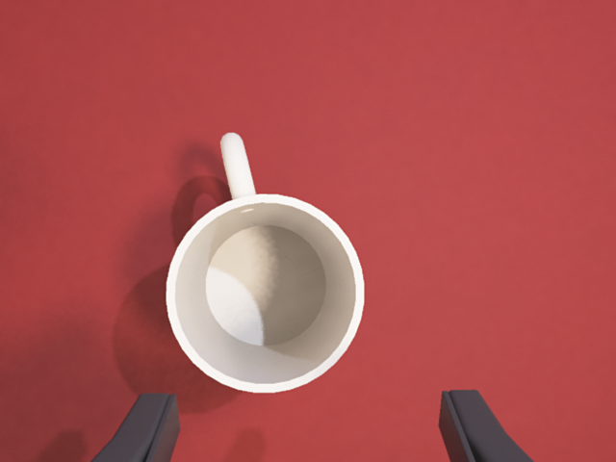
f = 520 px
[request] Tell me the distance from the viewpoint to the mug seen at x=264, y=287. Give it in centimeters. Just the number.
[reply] 29.3
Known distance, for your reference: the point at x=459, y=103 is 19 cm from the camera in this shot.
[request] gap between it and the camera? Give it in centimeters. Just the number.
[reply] 19
